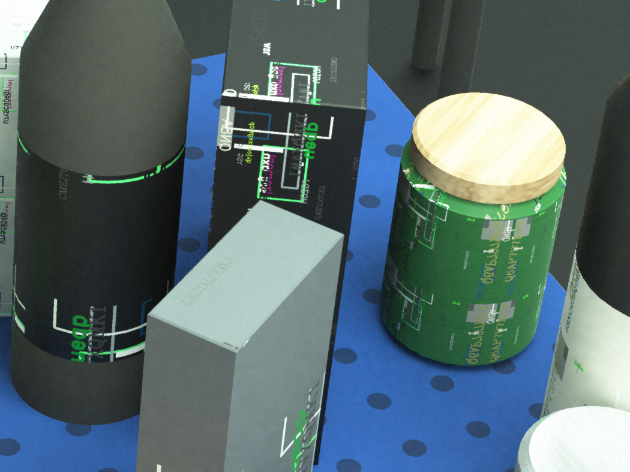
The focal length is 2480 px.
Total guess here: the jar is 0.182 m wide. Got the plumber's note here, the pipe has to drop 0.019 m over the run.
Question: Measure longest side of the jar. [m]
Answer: roughly 0.137 m

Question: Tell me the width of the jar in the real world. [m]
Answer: roughly 0.081 m

